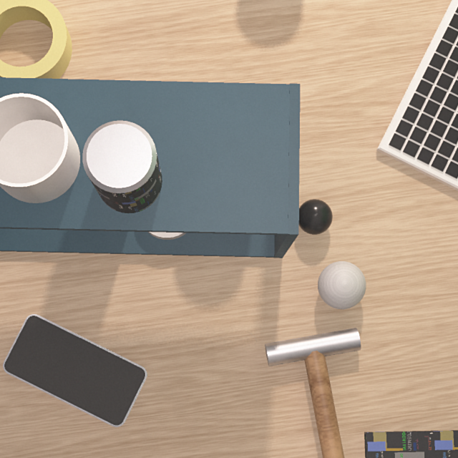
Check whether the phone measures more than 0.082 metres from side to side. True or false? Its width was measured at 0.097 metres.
true
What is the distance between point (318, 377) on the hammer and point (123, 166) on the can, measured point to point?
0.523 metres
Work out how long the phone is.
0.202 metres
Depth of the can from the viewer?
1.103 metres
